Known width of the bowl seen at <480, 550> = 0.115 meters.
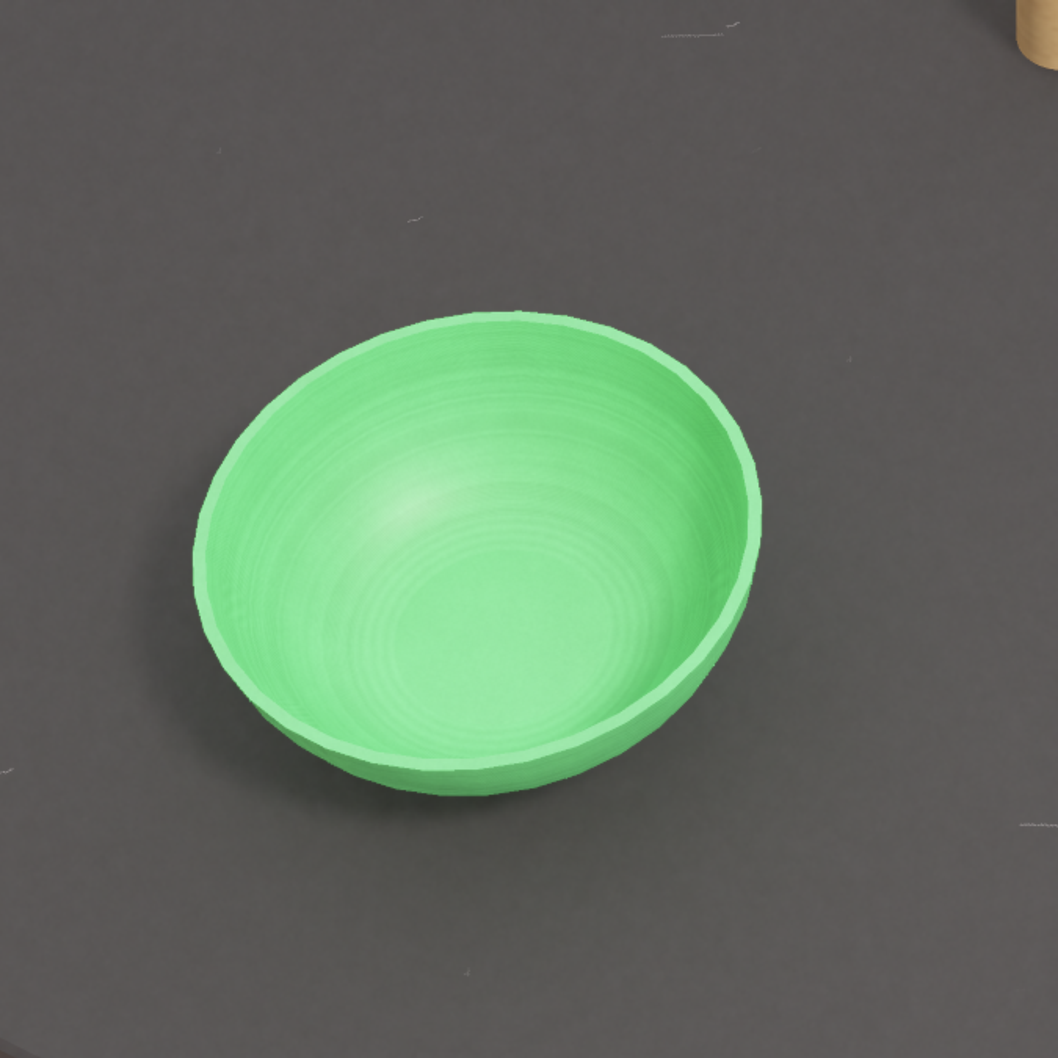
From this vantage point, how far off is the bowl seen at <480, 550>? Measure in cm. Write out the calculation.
True size: about 11.5 cm (from the question)
Edge pixels: (193, 554), (757, 554)
Size in pixels = 757 - 193 = 564 px
Focal length: about 2970 px
Distance from the camera = focal length * true size / size in pixels = 2970 * 11.5 / 564 = 60.6 cm
